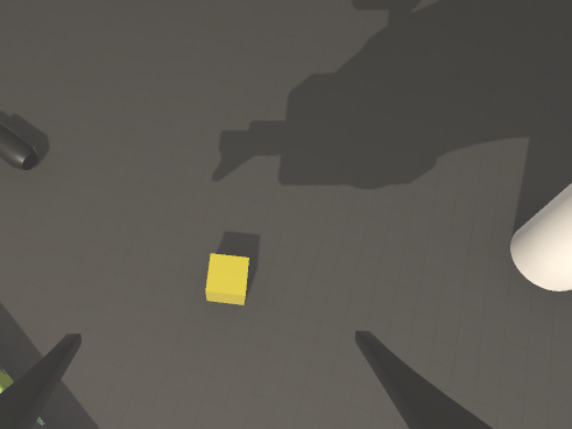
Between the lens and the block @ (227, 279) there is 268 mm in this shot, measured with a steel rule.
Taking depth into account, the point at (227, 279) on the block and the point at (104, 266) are 87 mm apart.
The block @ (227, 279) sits 268 mm from the camera.
